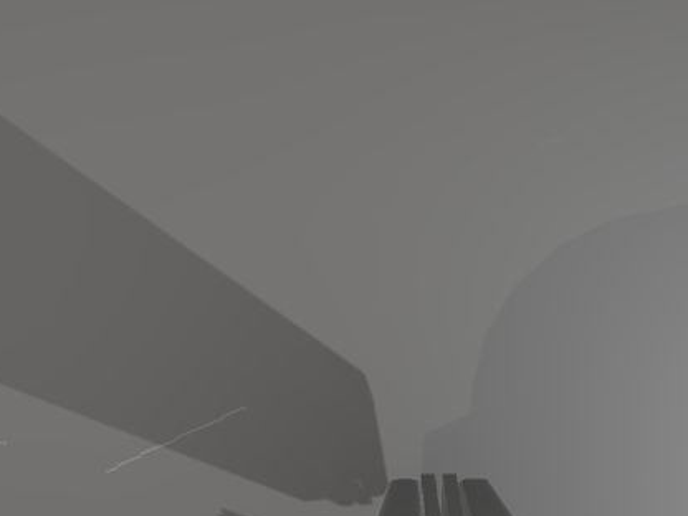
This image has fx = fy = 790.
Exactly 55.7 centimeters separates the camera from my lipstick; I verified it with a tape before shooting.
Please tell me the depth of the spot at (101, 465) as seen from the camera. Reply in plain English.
Roughly 11.3 centimeters.
